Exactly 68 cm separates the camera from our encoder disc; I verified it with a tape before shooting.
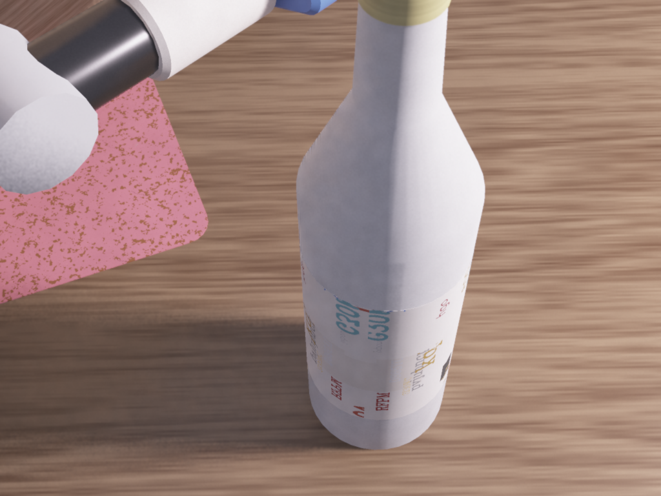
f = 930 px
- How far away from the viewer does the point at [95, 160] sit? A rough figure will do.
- 62 cm
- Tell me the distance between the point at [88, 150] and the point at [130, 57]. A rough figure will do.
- 5 cm
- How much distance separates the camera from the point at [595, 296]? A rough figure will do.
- 56 cm
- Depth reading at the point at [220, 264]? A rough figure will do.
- 58 cm
